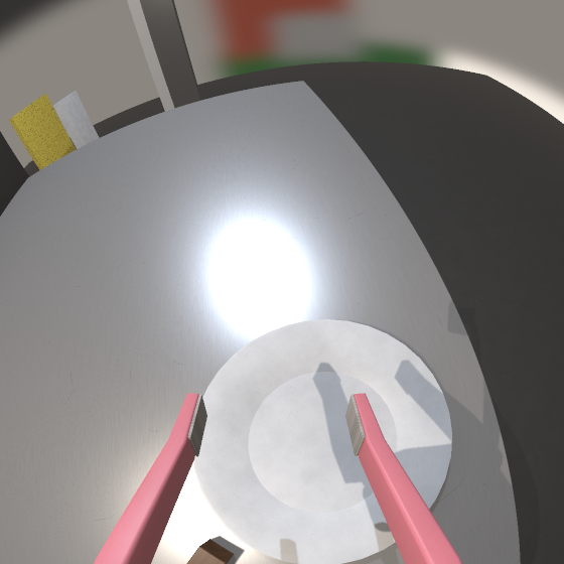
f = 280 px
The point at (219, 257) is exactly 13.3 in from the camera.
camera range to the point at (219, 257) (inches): 13.3
